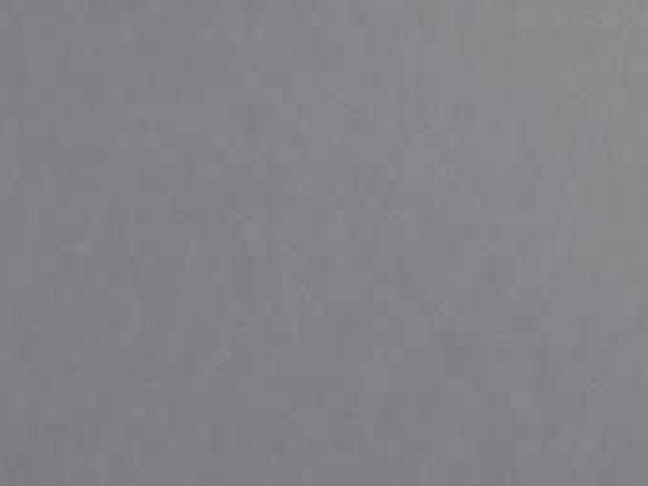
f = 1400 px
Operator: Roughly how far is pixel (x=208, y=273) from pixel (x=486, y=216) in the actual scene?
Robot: 1.8 inches.
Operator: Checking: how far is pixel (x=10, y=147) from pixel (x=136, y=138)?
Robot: 0.8 inches.
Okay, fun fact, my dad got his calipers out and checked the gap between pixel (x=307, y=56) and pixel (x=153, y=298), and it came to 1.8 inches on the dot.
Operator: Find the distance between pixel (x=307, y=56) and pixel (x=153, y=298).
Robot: 1.8 inches.
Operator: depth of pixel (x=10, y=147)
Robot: 8.1 inches.
